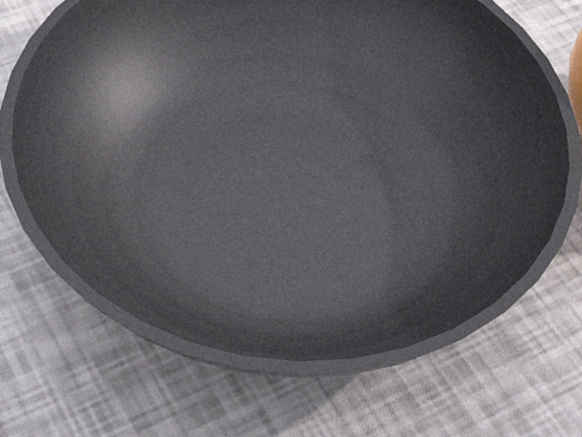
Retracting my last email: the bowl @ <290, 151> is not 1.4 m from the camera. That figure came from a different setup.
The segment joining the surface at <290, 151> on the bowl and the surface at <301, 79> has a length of 0.025 m.
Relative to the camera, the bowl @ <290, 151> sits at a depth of 0.314 m.
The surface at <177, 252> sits 0.292 m from the camera.
